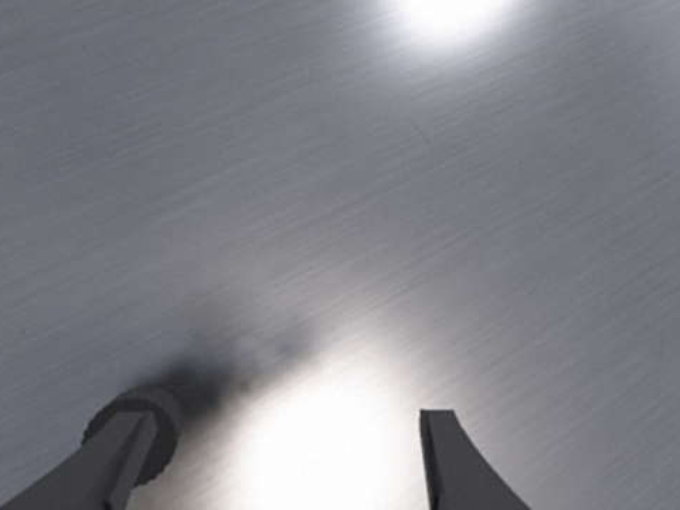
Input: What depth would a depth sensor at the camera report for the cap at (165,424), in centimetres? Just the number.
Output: 16.9
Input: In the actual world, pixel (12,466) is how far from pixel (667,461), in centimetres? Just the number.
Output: 27.6
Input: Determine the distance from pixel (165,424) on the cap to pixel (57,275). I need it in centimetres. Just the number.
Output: 6.9
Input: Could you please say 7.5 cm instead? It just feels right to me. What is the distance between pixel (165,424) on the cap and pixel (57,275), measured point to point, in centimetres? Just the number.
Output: 6.9
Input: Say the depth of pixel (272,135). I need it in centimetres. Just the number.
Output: 21.3
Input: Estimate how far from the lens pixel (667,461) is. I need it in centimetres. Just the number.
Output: 23.8
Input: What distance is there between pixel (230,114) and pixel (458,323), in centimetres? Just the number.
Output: 13
